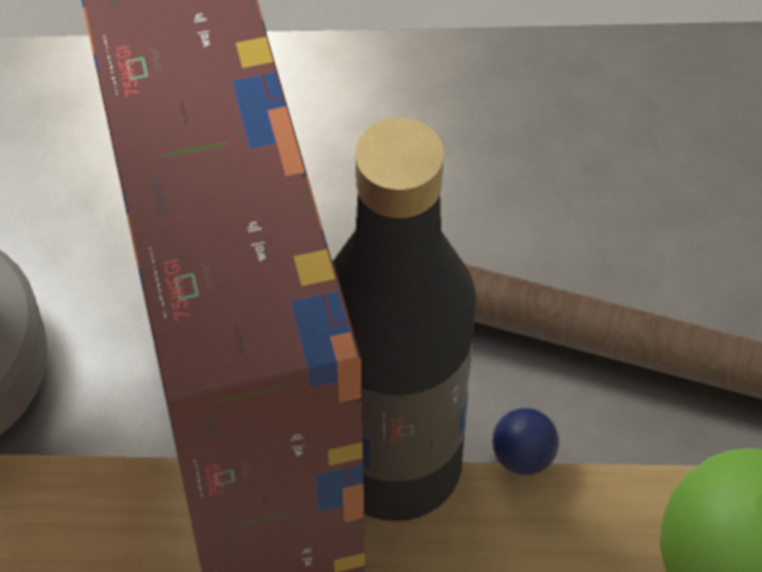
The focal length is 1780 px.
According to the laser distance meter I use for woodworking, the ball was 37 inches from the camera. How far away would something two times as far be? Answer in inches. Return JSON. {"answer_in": 74}
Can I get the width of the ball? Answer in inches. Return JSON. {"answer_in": 1.4}
